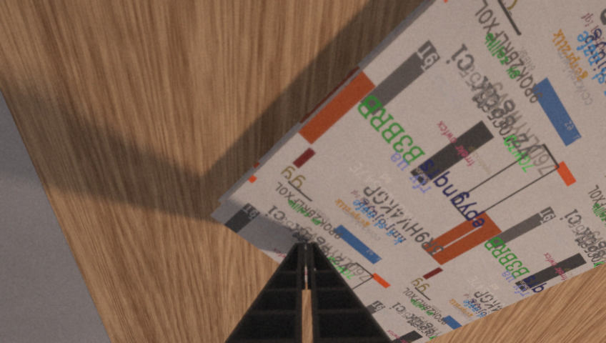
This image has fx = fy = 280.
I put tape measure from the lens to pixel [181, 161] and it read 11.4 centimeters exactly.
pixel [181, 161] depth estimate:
11.4 centimeters
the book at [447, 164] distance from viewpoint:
9.9 centimeters
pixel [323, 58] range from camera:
9.3 centimeters
